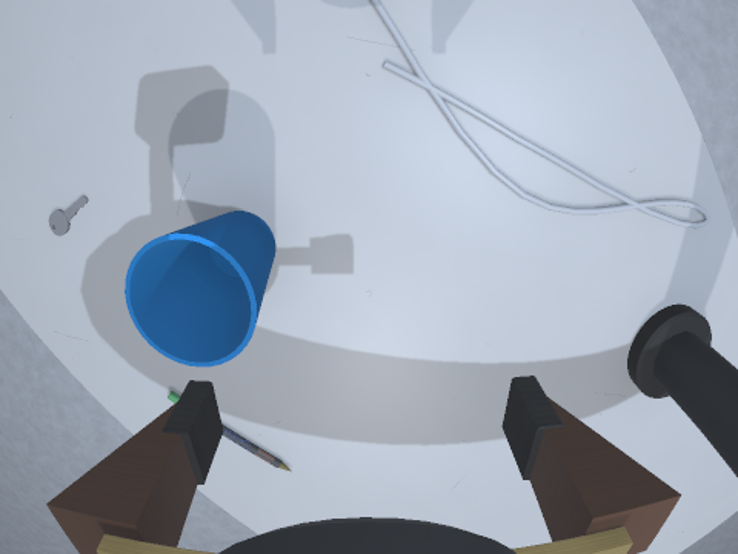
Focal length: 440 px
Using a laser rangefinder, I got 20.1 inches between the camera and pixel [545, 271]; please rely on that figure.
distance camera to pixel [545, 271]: 20.1 inches
